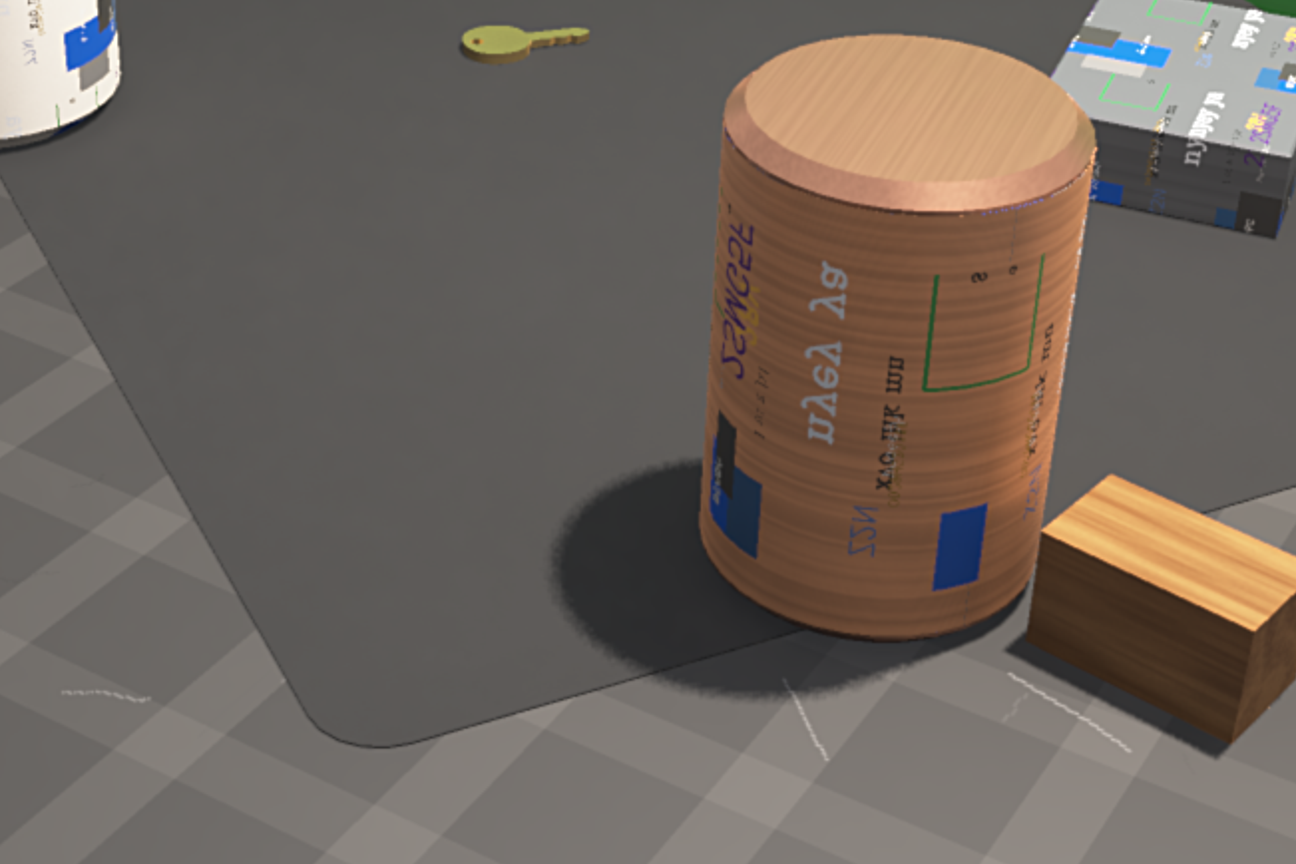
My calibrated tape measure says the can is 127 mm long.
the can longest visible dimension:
127 mm
